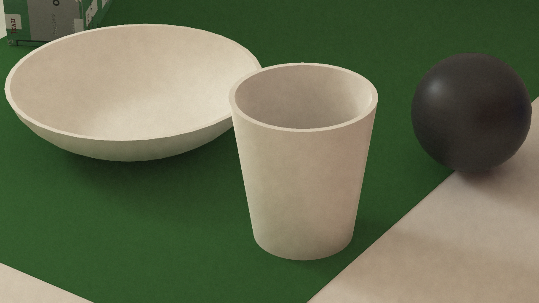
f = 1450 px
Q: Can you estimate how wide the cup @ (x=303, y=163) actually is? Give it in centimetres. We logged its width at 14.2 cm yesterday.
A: 14.2cm
